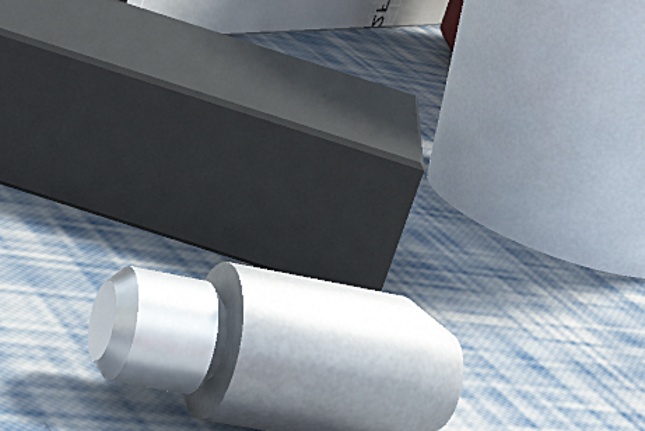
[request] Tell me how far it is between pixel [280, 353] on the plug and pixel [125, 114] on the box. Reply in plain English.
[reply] They're about 7 cm apart.
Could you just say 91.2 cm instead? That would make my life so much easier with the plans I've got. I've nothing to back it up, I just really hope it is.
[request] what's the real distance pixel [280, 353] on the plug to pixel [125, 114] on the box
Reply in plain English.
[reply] Roughly 7 cm.
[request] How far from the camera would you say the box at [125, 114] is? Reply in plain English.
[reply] Roughly 30.4 cm.
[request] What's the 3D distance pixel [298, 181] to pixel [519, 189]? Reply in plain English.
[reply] That's roughly 6.7 cm.
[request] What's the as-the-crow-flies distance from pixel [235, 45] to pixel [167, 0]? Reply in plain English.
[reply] approx 8 cm
